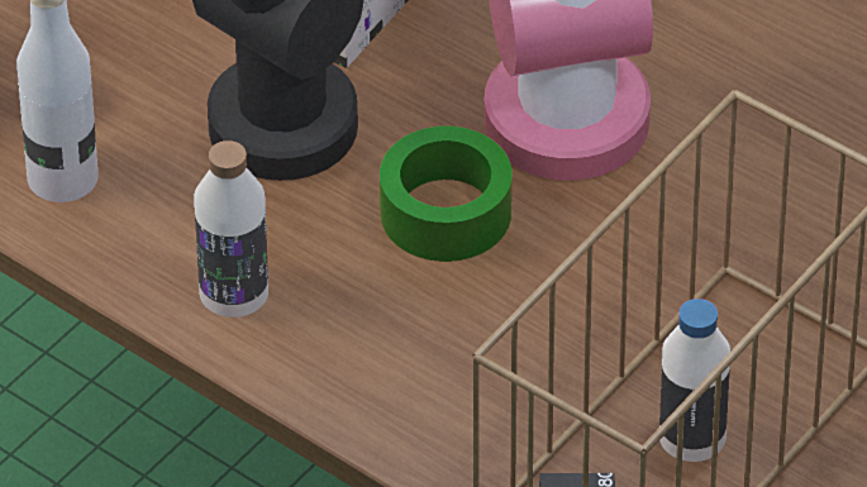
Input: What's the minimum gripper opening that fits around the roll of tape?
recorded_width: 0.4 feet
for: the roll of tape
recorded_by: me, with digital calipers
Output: 0.4 feet
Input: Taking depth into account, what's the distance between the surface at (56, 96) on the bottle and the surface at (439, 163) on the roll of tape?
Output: 1.2 feet
